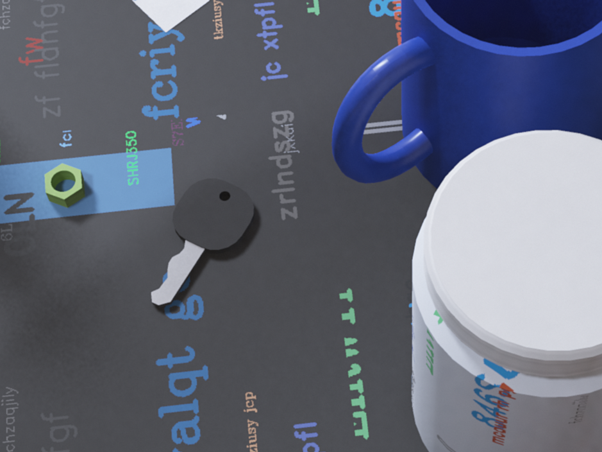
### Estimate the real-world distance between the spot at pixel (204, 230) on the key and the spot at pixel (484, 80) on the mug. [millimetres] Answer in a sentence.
A string stretched from the spot at pixel (204, 230) on the key to the spot at pixel (484, 80) on the mug would measure 125mm.

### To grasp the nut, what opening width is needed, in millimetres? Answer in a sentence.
Measured across, the nut comes to 14mm.

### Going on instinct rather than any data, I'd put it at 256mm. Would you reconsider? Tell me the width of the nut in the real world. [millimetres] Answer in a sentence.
In reality, the nut is 14mm wide.

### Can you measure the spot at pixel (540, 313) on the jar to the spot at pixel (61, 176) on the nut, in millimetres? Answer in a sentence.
Measured point to point, the spot at pixel (540, 313) on the jar and the spot at pixel (61, 176) on the nut are 225mm apart.

